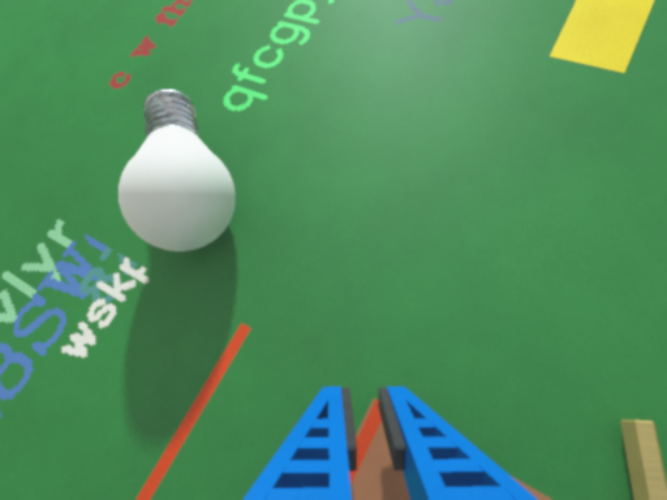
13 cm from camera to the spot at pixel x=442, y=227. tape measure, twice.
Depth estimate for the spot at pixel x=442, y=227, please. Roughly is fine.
13 cm
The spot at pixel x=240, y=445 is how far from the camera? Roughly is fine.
~12 cm
